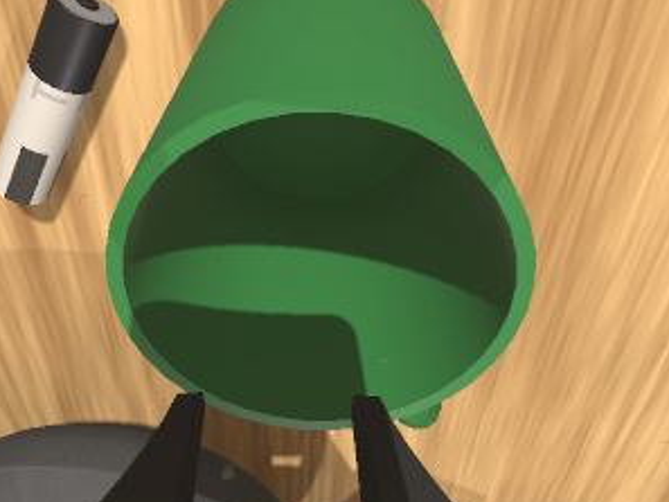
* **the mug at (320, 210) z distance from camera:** 19.6 centimeters
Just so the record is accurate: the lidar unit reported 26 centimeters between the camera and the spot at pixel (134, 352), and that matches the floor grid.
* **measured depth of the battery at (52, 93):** 17.3 centimeters
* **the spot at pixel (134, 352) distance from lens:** 26 centimeters
